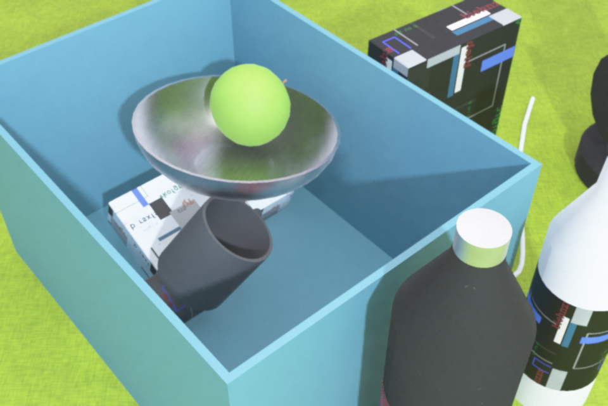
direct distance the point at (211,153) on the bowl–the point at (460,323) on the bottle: 37cm.
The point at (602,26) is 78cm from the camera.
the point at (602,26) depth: 78cm.
